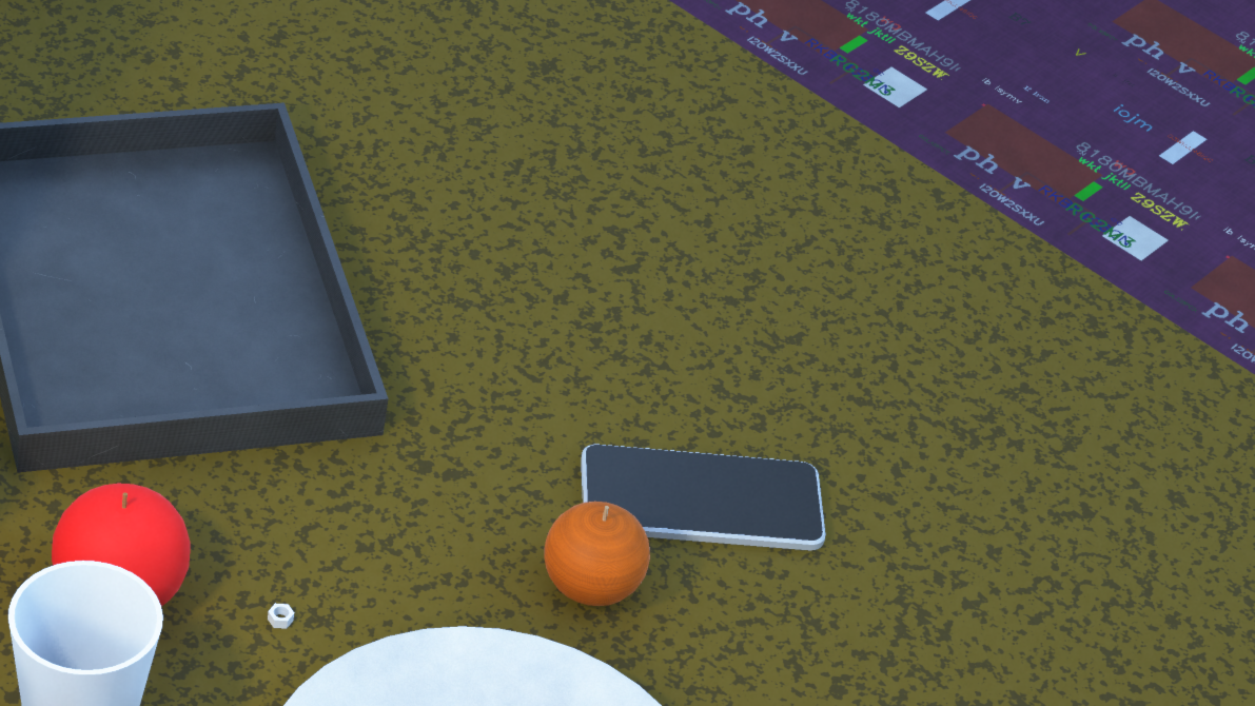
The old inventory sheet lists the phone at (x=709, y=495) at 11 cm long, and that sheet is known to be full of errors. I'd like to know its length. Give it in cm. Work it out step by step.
Depth ≈ 196.1 cm
Edge pixels: (581, 487), (821, 507)
Size in the image = √((821 − 581)² + (507 − 487)²) = 241 px
Focal length ≈ 3240 px
Physical size = depth × size in the image / focal length = 196.1 × 241 / 3240 = 14.6 cm
